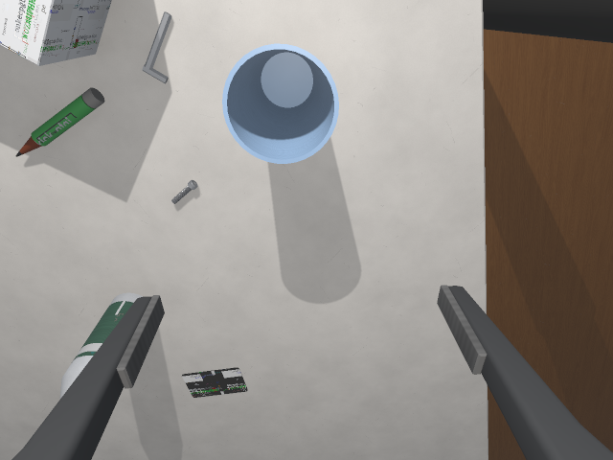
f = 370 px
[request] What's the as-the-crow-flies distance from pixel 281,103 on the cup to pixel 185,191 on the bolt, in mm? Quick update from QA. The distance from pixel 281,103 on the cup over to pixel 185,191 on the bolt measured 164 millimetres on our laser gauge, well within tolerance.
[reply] I get 164 mm.
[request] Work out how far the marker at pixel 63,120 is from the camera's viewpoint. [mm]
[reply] That's 416 mm.
